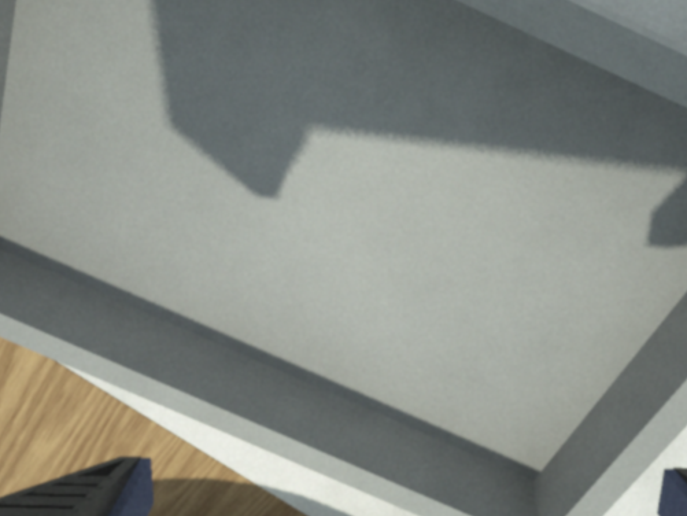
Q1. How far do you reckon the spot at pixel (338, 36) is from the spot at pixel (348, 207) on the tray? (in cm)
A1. 3.8

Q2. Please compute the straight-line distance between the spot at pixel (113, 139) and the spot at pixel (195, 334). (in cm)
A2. 5.5

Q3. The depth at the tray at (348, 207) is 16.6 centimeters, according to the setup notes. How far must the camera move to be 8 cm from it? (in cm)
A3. 8.6

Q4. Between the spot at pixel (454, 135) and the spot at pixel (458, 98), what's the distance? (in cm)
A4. 0.8

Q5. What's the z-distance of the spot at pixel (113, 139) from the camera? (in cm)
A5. 16.9

